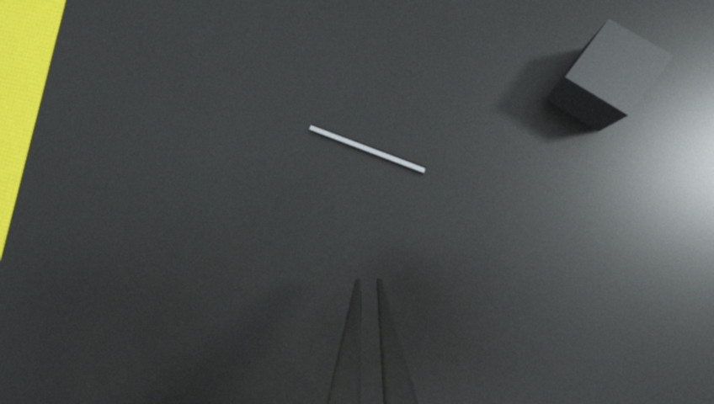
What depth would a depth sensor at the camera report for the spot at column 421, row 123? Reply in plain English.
Measured from the camera, the spot at column 421, row 123 is 20.8 cm away.
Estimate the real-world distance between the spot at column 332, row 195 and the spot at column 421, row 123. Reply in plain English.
Between the spot at column 332, row 195 and the spot at column 421, row 123, the distance is 6 cm.
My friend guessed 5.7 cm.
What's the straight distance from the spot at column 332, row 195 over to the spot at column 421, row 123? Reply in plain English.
Taking depth into account, the spot at column 332, row 195 and the spot at column 421, row 123 are 6 cm apart.
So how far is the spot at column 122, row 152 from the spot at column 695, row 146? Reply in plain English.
The 3D distance between the spot at column 122, row 152 and the spot at column 695, row 146 comes to 30 cm.
